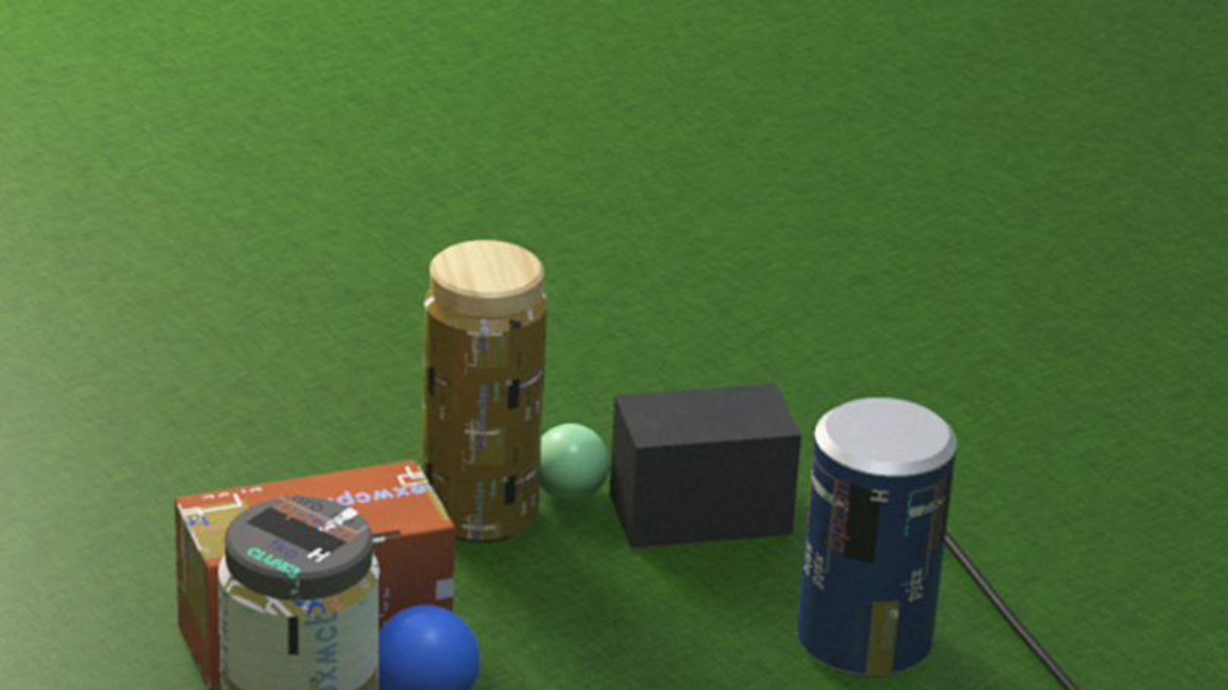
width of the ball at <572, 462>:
0.03 m
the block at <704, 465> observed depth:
1.69 m
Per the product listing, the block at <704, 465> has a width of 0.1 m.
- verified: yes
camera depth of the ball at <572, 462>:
1.81 m
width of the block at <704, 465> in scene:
0.1 m
